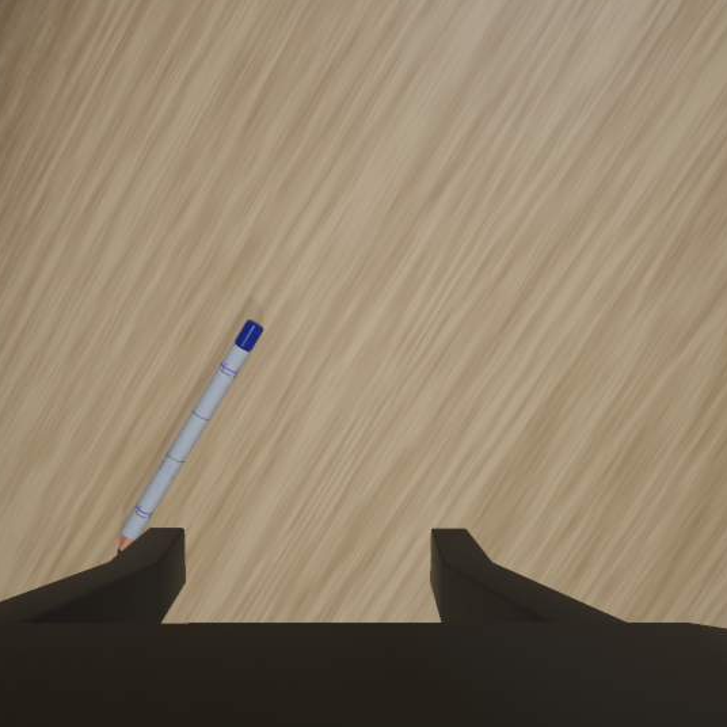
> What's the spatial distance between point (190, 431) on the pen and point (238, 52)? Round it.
Around 18 centimetres.
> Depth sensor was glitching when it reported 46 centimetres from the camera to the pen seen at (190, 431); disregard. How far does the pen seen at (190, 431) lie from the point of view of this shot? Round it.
Around 29 centimetres.
